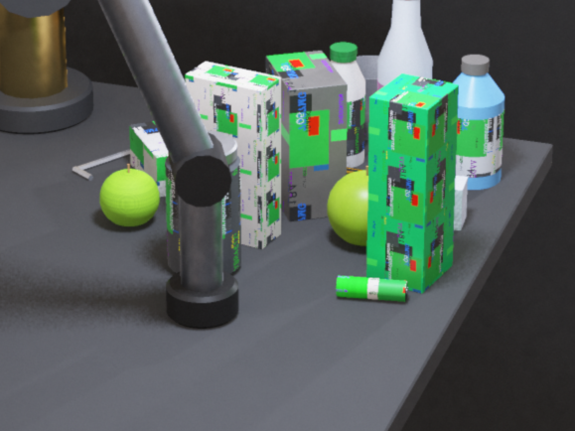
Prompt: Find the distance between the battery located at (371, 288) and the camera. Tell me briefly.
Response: Depth: 7.1 ft.

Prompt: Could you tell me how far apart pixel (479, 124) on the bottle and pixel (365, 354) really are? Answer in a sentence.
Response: It's about 1.3 ft.

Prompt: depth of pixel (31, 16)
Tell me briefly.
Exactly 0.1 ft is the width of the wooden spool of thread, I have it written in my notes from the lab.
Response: Maybe 8.2 ft.

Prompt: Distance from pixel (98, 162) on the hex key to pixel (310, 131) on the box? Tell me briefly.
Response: ~1 ft

